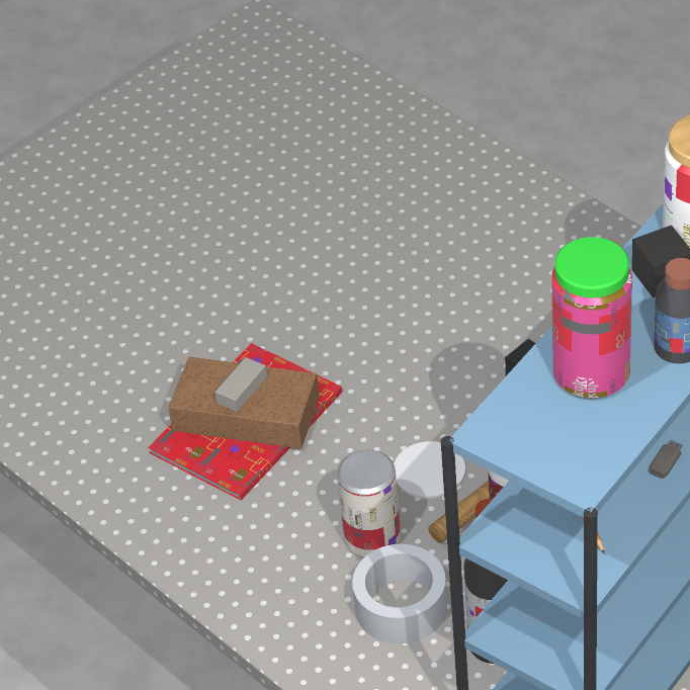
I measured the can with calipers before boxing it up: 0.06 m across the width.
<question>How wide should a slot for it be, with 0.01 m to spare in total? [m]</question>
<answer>0.07 m</answer>
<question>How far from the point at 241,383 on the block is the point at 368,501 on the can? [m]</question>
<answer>0.25 m</answer>
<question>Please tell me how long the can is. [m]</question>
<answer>0.11 m</answer>
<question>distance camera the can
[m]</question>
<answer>2.47 m</answer>
